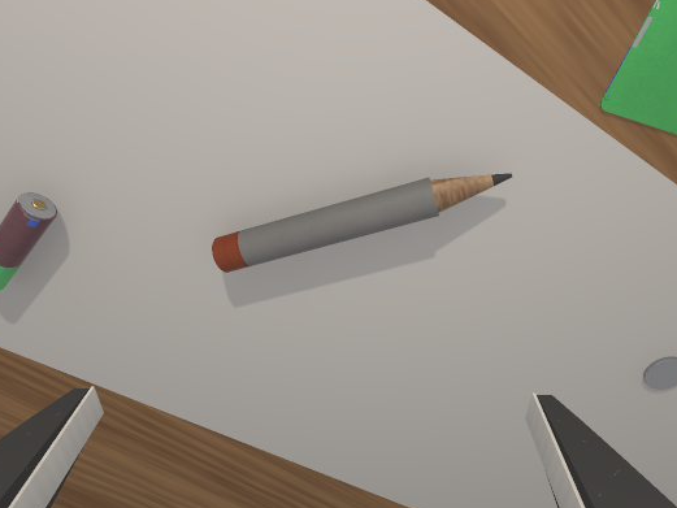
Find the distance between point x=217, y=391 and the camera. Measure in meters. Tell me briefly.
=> About 0.25 meters from the camera.
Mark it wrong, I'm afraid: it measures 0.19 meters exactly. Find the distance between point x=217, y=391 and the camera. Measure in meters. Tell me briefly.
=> 0.19 meters from the camera.
